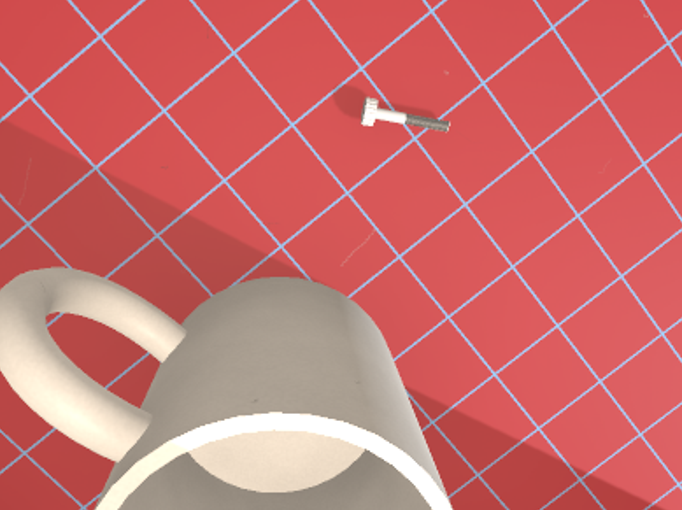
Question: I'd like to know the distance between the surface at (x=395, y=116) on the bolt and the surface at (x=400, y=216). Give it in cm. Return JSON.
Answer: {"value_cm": 2.8}

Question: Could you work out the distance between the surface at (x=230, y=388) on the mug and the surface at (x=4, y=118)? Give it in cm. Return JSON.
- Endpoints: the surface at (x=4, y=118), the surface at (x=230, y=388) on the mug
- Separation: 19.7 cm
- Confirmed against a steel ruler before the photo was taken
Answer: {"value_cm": 19.7}

